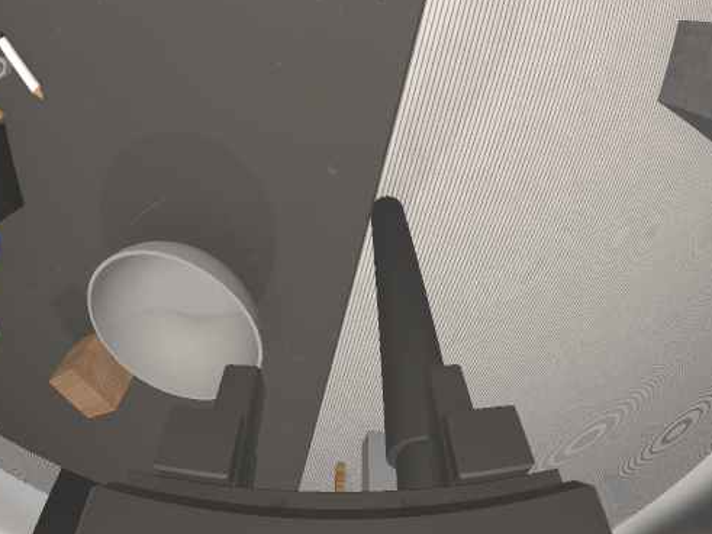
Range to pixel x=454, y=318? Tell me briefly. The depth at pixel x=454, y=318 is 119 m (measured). It looks closer to 119 centimetres, so I'd double-check that 119 m.
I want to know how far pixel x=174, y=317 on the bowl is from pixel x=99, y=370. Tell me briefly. About 11 centimetres, straight-line.
